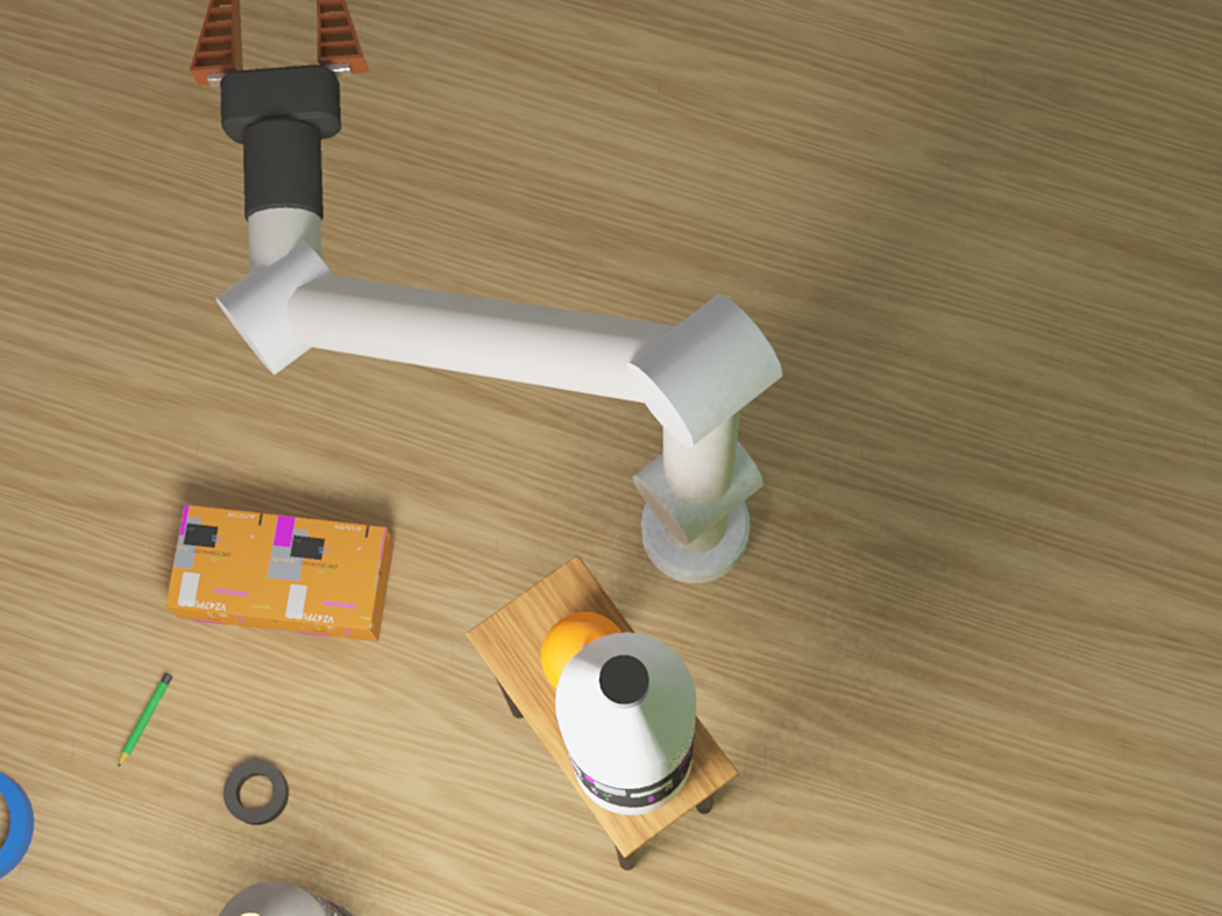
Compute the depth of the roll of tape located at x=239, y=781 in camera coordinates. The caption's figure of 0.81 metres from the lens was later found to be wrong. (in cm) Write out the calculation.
Physical size ≈ 5.4 cm
Edges: (233, 815), (278, 770)
Apparent size = sqrt((278 - 233)^2 + (815 - 770)^2) = 64 px
Focal length ≈ 2030 px
Distance from the camera = focal length * physical size / apparent size = 2030 * 5.4 / 64 = 171.3 cm
